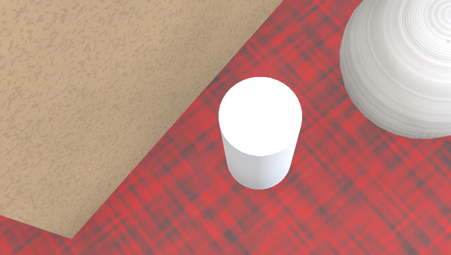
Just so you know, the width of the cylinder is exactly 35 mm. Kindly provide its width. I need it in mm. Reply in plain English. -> 35 mm wide.
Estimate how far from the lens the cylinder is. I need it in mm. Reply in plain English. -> The camera is 243 mm from the cylinder.
